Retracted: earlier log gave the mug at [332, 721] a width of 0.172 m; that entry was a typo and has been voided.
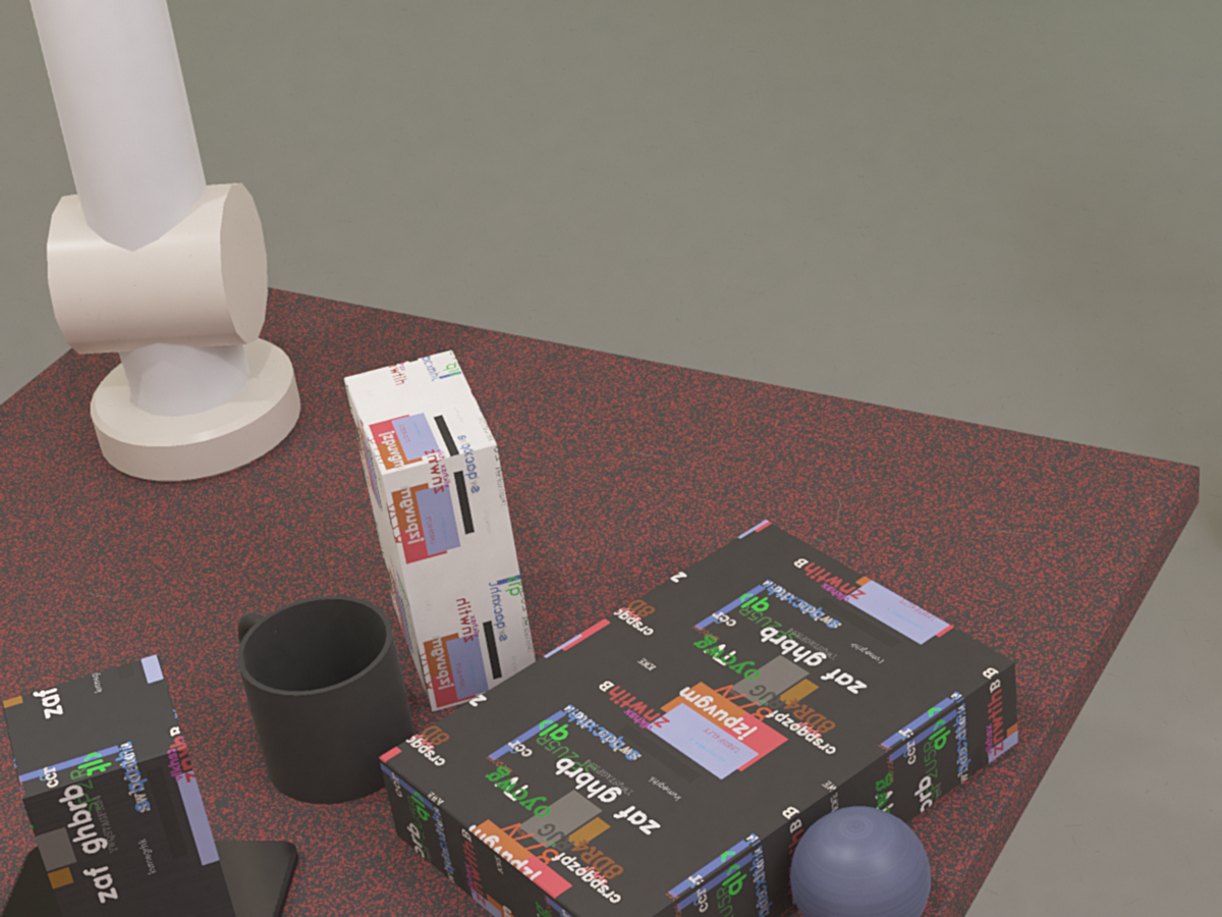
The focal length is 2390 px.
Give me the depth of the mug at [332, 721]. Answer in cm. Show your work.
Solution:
Physical size: about 8.1 cm
Edge pixels: (252, 718), (403, 681)
Size in pixels = sqrt((403 - 252)^2 + (718 - 681)^2) = 155 px
Distance = focal length * physical size / size in pixels = 2390 * 8.1 / 155 = 124.9 cm
